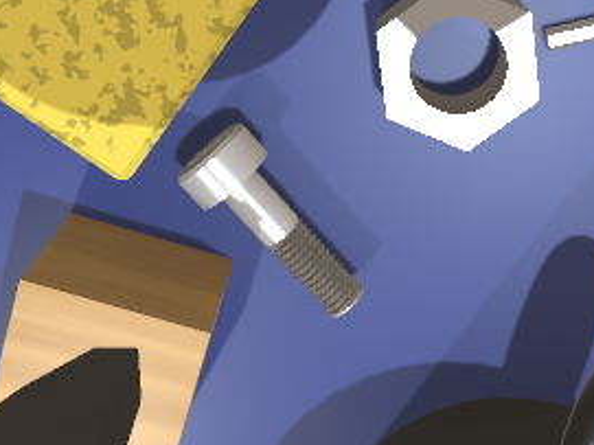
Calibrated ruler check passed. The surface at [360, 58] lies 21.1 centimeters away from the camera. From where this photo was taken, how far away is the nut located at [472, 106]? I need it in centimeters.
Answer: The camera is 20.2 centimeters from the nut located at [472, 106].
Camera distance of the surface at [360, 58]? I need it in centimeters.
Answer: The depth is 21.1 centimeters.
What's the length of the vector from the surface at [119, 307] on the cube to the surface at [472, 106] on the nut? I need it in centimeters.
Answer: Straight line: 7.1 centimeters.
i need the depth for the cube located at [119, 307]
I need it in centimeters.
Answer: 19.5 centimeters from the camera.
